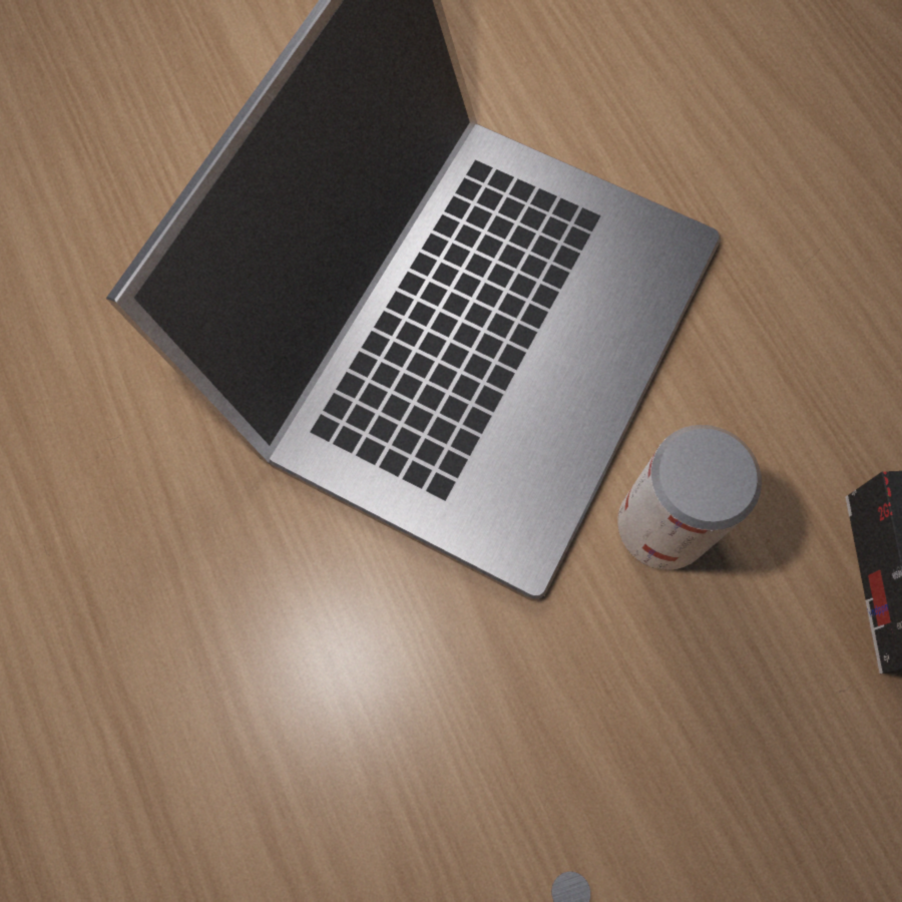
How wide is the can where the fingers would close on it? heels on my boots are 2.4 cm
The span of the can from edge to edge is 6.1 cm.
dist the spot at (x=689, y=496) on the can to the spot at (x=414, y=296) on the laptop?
A straight line from the spot at (x=689, y=496) on the can to the spot at (x=414, y=296) on the laptop would be 27.6 cm long.
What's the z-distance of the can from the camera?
Relative to the camera, the can sits at a depth of 56.8 cm.
